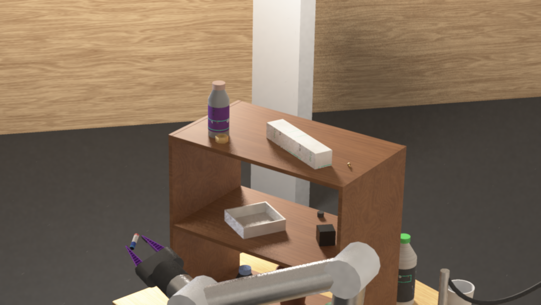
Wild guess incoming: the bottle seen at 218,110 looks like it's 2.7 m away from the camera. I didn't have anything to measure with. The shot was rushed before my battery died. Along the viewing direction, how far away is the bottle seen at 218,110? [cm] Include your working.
Actual span ≈ 4.9 cm
Edge pixels: (208, 109), (229, 109)
Span in pixels = 229 − 208 = 21 px
Focal length ≈ 1330 px
Depth = focal length × actual span ÷ span in pixels = 1330 × 4.9 ÷ 21 = 310.3 cm
